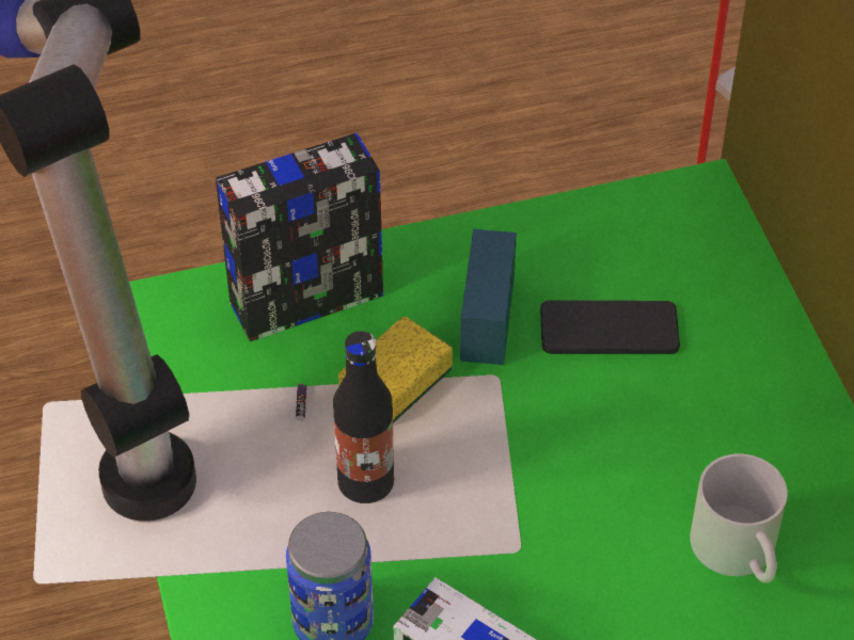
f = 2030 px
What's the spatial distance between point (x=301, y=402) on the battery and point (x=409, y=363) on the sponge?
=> About 0.12 m, straight-line.
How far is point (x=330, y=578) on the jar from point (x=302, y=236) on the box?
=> Roughly 0.43 m.
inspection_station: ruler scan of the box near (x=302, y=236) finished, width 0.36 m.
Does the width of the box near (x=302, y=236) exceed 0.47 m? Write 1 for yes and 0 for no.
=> 0
